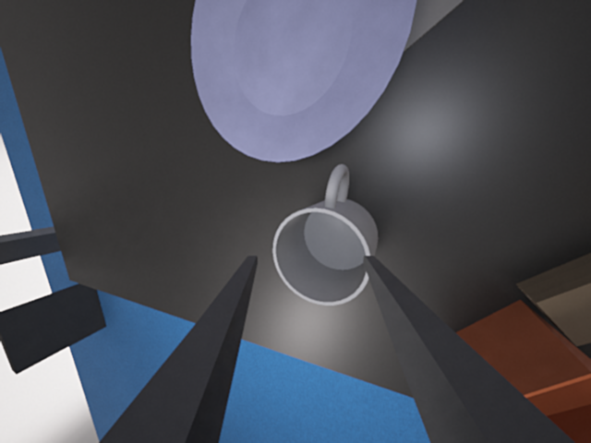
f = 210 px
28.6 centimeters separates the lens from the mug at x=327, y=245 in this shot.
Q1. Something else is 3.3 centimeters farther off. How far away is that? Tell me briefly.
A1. It works out to 31.9 centimeters.

